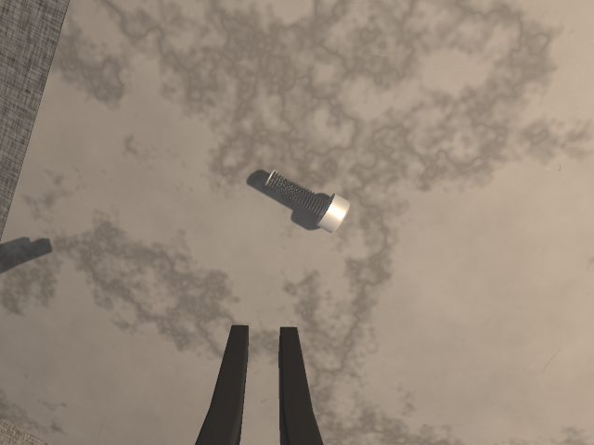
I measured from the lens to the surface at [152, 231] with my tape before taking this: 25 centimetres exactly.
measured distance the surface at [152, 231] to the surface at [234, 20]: 14.2 centimetres.
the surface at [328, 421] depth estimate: 28.3 centimetres.
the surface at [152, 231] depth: 25 centimetres.
